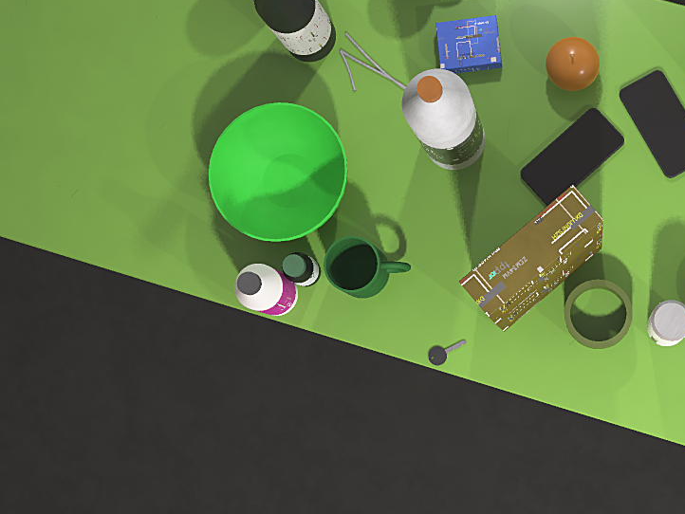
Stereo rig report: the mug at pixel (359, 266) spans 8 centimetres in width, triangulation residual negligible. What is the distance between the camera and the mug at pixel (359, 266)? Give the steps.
True span = 8.0 cm (as stated)
Endpoints: (327, 250), (386, 283)
Span in pixels = √((386 - 327)² + (283 - 250)²) = 68 px
Focal length ≈ 1360 px
Distance = focal length · true span / span in pixels = 1360 · 8.0 / 68 = 160.0 cm
